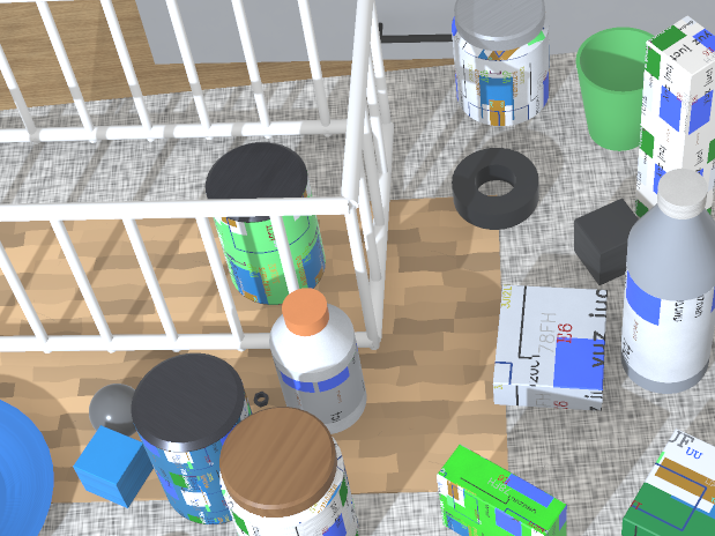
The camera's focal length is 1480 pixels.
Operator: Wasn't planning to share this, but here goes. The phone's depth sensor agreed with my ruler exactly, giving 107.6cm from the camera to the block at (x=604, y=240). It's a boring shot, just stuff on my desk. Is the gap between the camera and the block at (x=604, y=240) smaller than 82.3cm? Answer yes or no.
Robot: no
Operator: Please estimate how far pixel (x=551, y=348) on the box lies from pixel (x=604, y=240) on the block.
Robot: 9.6cm
